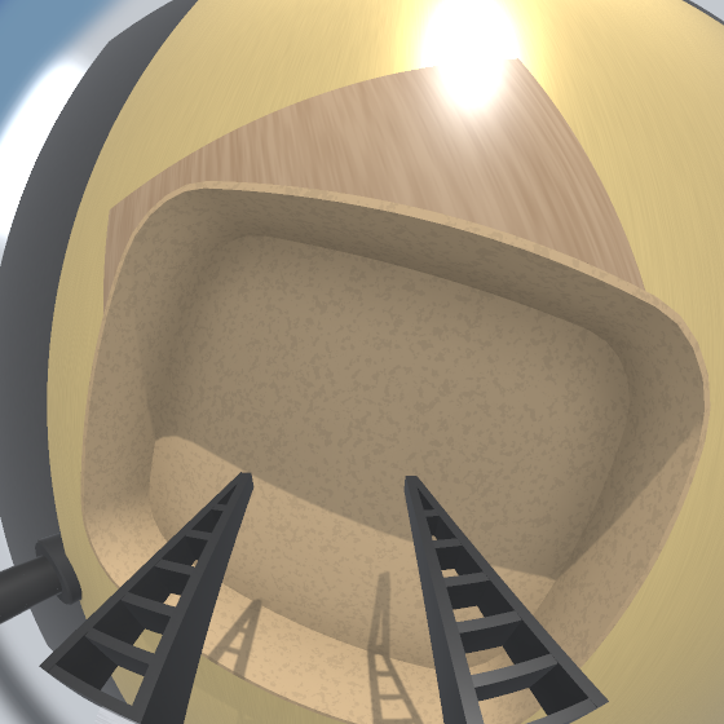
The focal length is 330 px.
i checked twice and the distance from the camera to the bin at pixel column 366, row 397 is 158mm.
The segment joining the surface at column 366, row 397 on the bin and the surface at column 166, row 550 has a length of 110mm.
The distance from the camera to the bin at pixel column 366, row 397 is 158mm.
